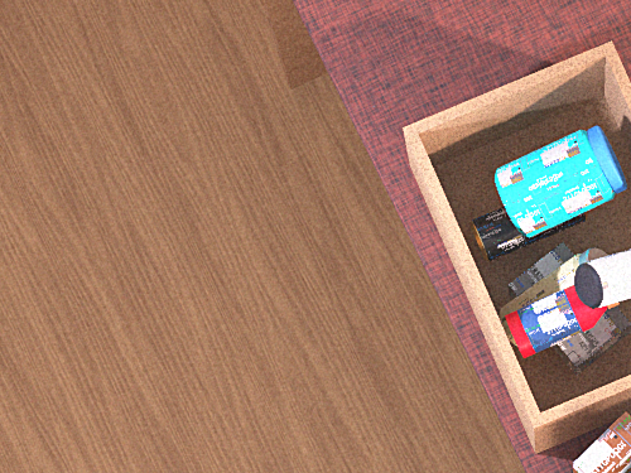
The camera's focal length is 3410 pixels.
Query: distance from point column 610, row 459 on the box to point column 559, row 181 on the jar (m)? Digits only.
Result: 0.33
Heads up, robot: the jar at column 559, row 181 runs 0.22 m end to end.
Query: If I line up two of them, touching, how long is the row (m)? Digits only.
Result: 0.44
